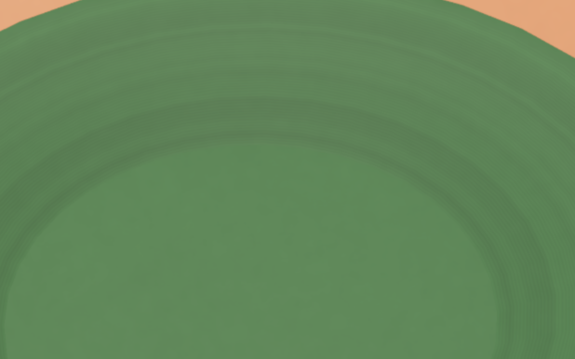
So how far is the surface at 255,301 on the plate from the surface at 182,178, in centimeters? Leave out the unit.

3.5

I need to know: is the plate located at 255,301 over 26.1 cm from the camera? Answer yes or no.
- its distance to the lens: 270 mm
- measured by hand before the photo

yes

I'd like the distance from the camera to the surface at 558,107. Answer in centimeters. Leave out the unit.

28.9

